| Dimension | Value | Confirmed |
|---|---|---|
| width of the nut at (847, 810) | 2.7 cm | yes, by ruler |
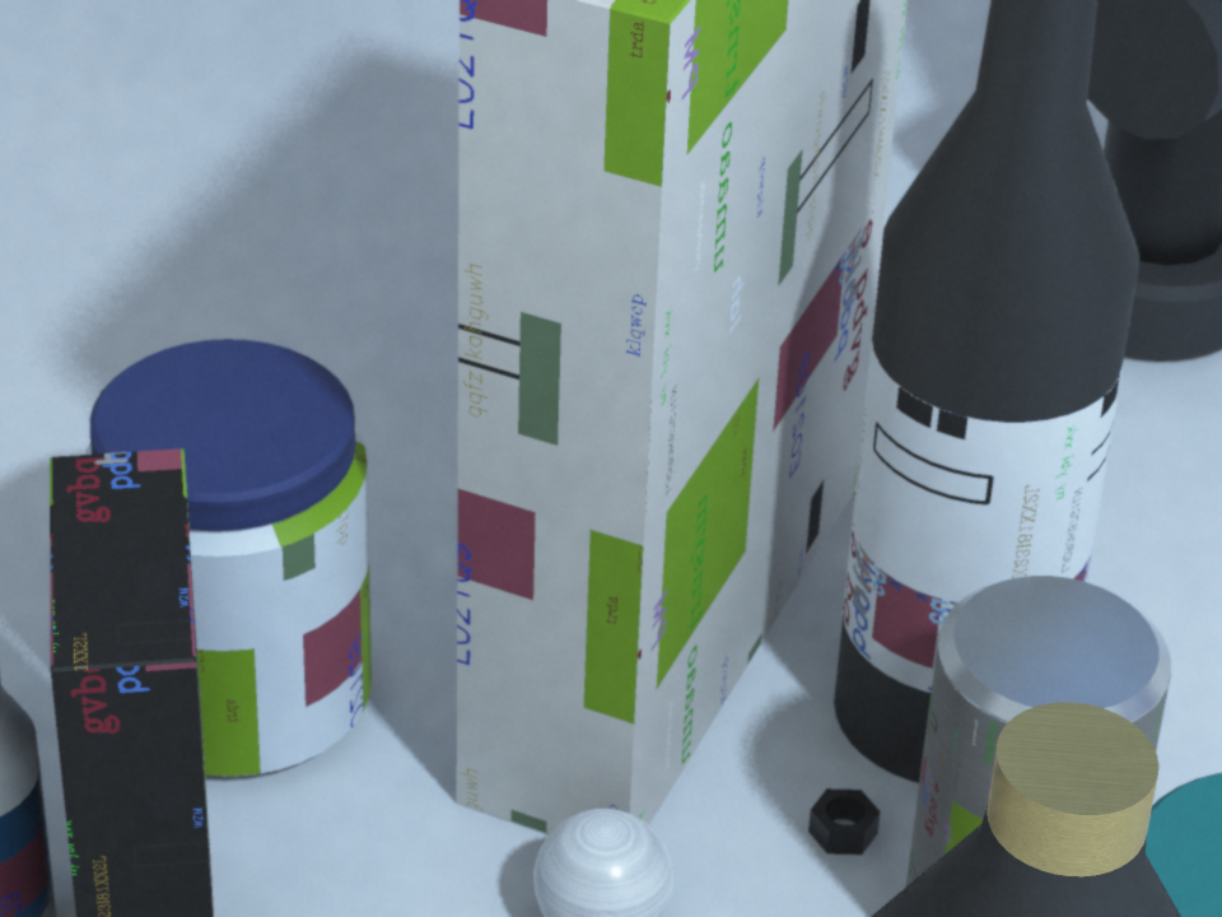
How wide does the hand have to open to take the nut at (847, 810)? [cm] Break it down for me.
Physical size = 2.7 cm (your figure)
Answer: 2.7 cm
